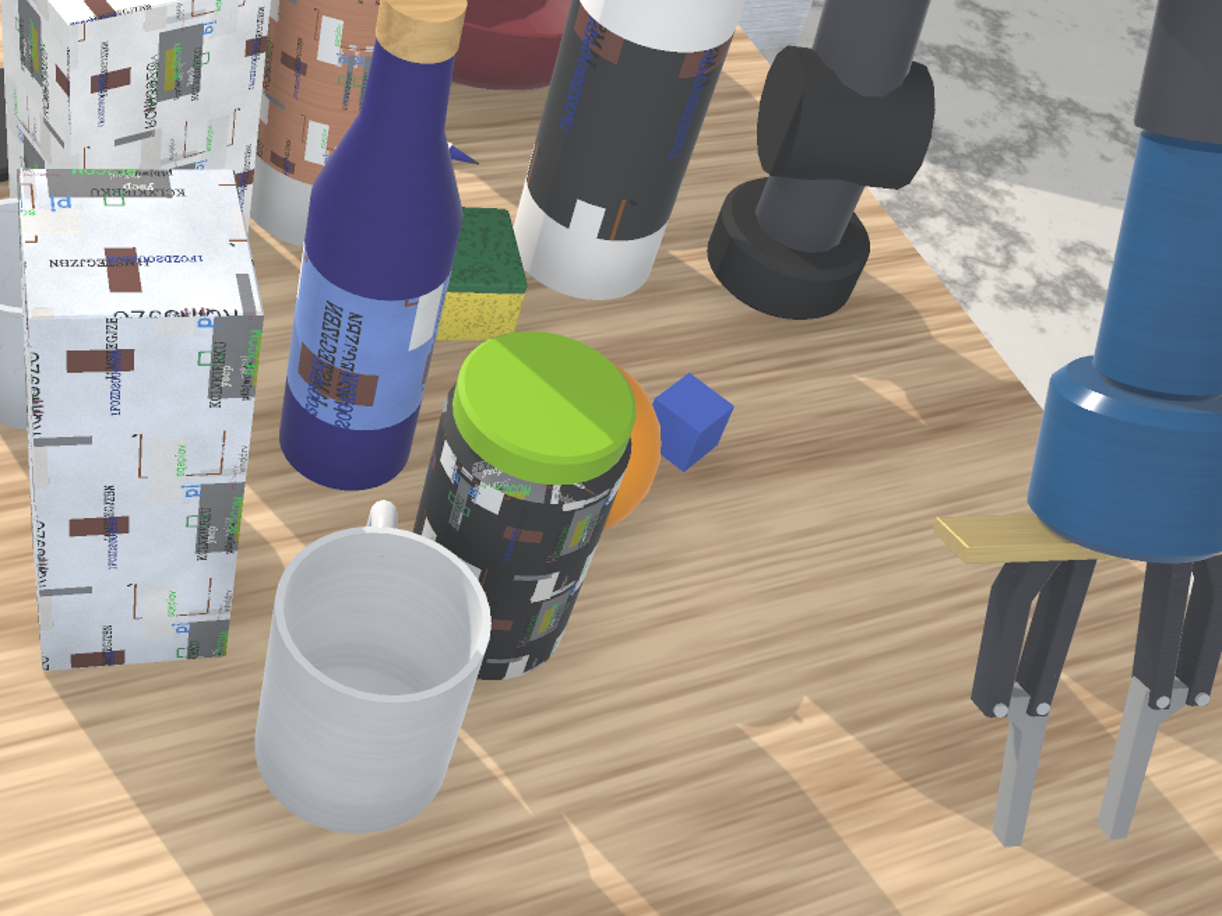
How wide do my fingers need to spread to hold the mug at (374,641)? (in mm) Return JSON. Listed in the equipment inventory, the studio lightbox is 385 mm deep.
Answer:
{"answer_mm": 73}
